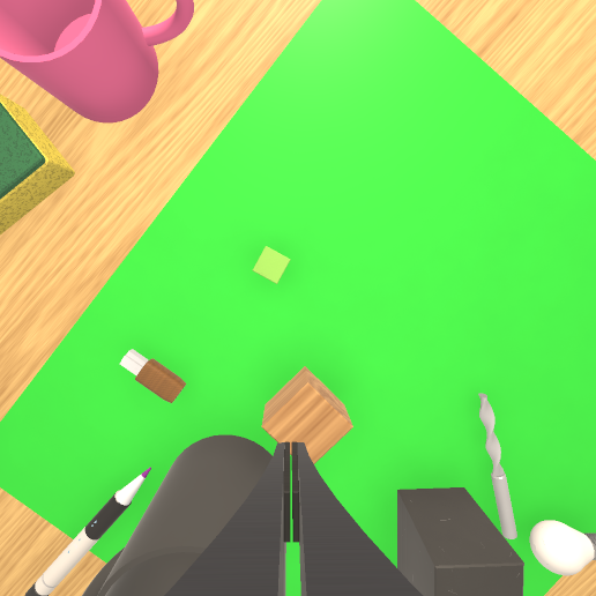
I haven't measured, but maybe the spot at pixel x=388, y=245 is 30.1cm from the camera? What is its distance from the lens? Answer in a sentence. Seen from the camera, the spot at pixel x=388, y=245 lies at a depth of 27.6cm.
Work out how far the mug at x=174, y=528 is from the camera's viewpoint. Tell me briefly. Measured from the camera, the mug at x=174, y=528 is 18.4cm away.
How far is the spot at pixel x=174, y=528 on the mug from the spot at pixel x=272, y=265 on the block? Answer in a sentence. Between the spot at pixel x=174, y=528 on the mug and the spot at pixel x=272, y=265 on the block, the distance is 15.7cm.
